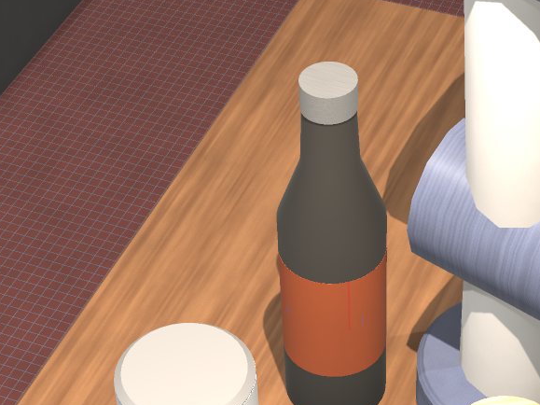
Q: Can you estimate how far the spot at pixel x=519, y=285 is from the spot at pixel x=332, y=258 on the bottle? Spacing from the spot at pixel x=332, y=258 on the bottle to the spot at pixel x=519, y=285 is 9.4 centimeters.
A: 9.4 centimeters.
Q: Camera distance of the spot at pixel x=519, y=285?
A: 78.2 centimeters.
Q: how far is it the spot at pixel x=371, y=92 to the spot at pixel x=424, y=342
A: 26 centimeters.
